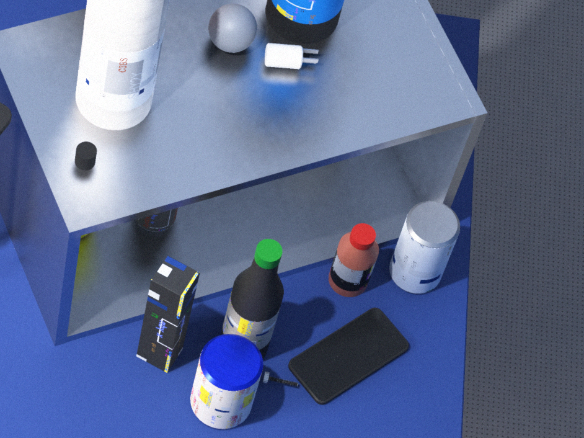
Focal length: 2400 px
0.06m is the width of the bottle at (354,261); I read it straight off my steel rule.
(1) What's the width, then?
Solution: 0.06m
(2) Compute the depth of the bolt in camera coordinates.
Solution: 3.5m
